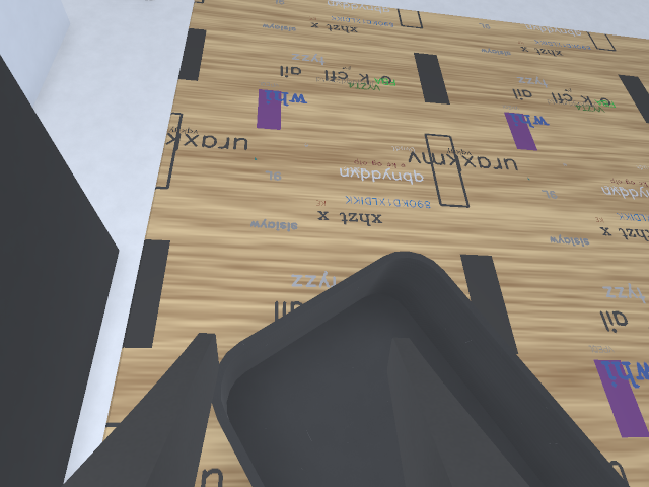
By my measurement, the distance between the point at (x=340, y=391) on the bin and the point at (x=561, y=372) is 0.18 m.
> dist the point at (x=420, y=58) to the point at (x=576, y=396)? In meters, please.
0.396 m
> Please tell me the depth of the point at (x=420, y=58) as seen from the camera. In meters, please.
0.492 m
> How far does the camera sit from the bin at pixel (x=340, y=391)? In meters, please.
0.282 m
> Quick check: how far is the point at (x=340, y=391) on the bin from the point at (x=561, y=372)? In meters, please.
0.18 m
